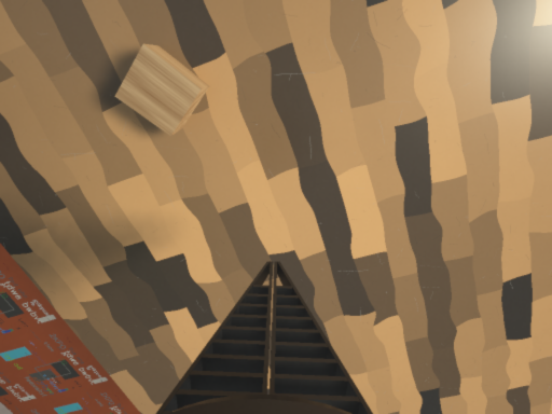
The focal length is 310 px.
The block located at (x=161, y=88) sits 194 millimeters from the camera.
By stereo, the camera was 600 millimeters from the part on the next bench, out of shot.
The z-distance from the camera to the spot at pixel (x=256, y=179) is 247 millimeters.
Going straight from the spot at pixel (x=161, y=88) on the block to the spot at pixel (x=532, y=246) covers 320 millimeters.
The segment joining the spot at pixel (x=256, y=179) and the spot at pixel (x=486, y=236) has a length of 202 millimeters.
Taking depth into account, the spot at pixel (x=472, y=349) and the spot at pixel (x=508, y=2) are 308 millimeters apart.
